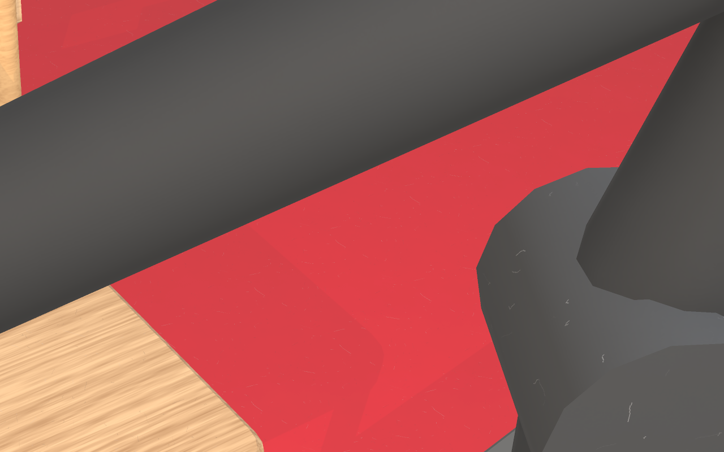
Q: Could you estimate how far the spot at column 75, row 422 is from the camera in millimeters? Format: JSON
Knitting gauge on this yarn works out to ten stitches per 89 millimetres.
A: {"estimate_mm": 1331}
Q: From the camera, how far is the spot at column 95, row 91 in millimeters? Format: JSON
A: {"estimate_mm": 400}
